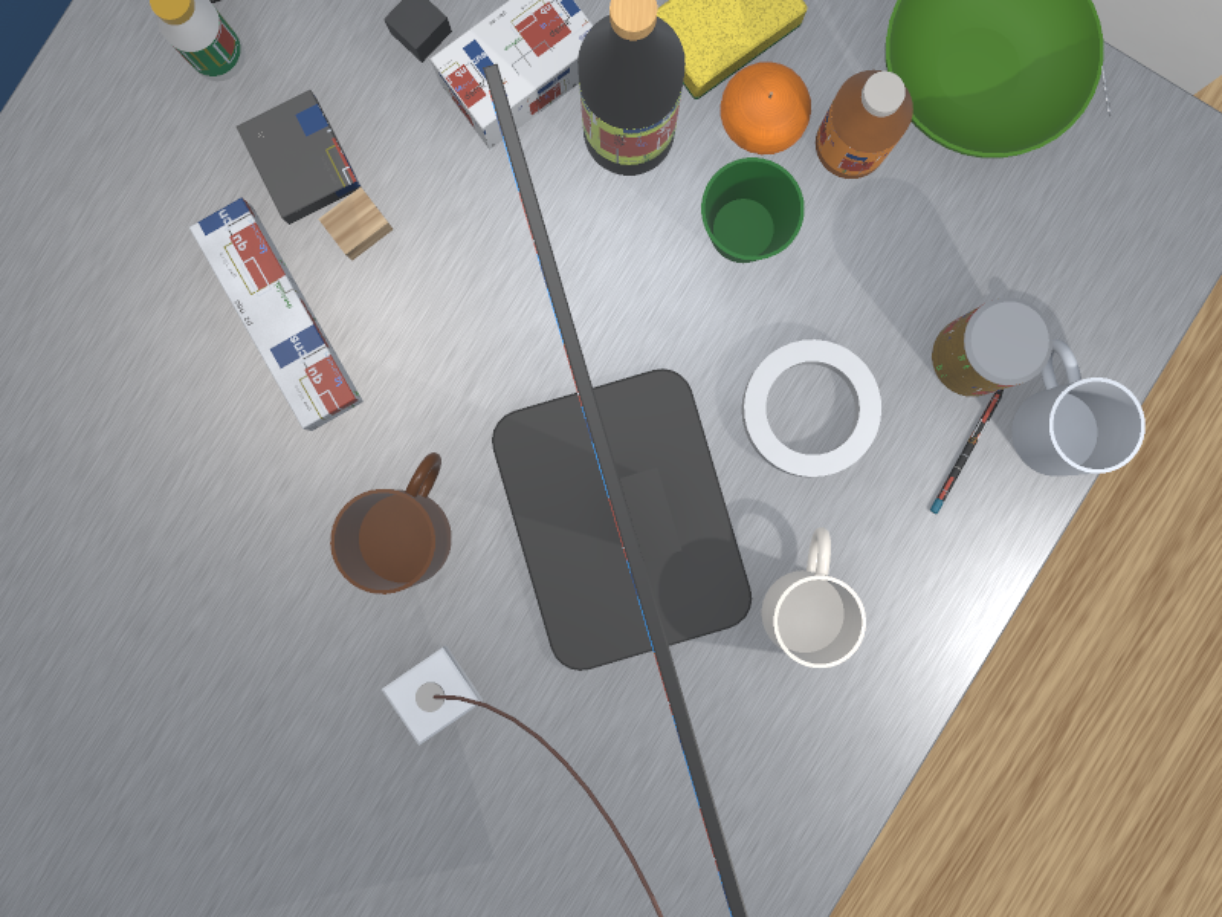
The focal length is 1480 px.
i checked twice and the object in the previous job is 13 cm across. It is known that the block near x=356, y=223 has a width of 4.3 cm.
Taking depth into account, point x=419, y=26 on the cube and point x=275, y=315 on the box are 25.9 cm apart.
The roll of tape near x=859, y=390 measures 11.2 cm across.
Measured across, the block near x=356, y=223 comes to 4.3 cm.
